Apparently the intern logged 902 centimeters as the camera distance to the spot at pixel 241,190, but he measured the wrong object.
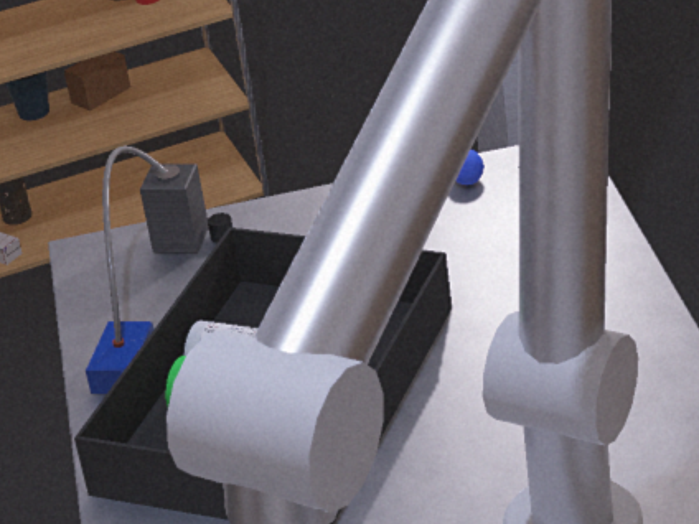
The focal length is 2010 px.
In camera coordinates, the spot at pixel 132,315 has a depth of 228 centimeters.
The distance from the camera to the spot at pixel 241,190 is 411 centimeters.
